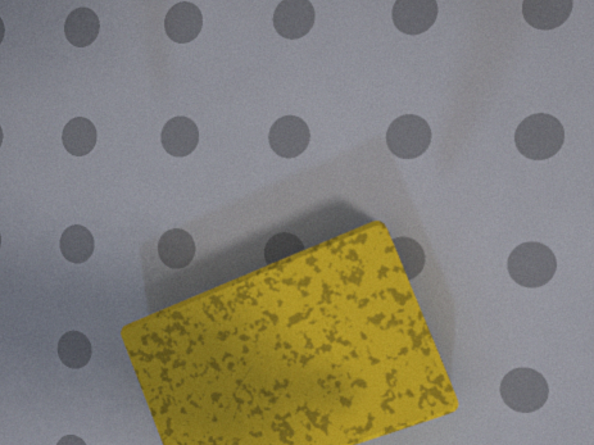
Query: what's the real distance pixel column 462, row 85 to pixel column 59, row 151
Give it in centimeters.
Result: ~18 centimeters
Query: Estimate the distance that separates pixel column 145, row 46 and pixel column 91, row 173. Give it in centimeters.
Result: Roughly 6.2 centimeters.
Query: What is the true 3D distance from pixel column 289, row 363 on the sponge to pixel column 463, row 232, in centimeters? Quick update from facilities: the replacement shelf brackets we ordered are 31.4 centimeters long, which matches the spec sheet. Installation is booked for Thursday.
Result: Somewhere around 8.6 centimeters.
